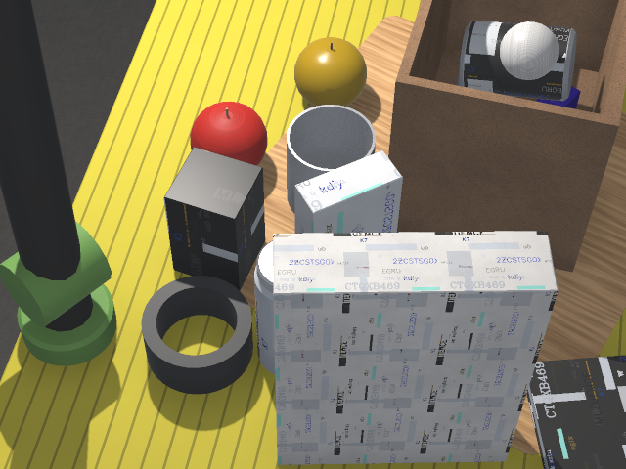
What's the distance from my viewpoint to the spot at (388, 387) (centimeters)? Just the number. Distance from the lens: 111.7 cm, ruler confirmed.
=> 111.7
